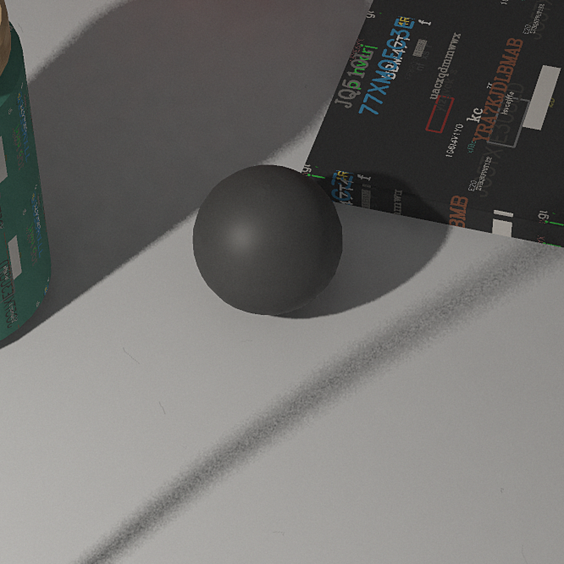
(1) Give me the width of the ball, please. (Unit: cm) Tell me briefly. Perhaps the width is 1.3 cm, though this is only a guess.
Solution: Just about 5.5 cm.
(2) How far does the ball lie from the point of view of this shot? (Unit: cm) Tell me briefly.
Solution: 85.6 cm or so.
